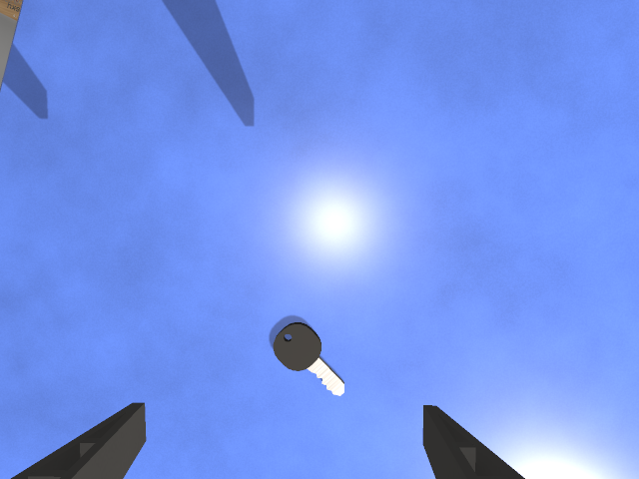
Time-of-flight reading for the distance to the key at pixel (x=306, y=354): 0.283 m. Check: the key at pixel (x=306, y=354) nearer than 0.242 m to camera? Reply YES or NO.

NO

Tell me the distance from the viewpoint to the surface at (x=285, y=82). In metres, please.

0.271 m

